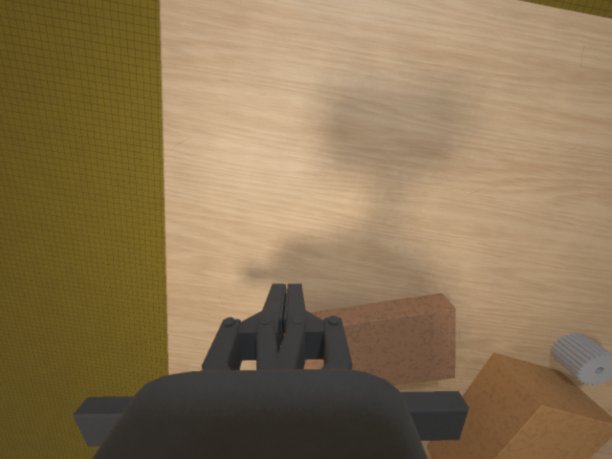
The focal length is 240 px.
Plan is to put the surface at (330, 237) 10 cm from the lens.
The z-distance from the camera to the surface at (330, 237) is 18 cm.
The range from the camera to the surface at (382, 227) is 18 cm.
